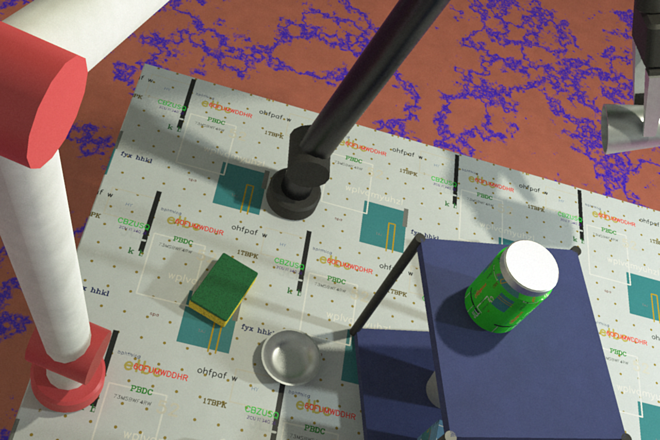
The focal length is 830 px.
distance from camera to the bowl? Approximately 48.2 inches.
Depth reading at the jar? Roughly 36.1 inches.
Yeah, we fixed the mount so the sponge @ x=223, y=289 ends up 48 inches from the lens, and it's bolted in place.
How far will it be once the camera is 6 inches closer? That would be 42 inches.
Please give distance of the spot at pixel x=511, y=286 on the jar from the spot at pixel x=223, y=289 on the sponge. Straight line: 18.7 inches.
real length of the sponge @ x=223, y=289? 3.9 inches end to end.
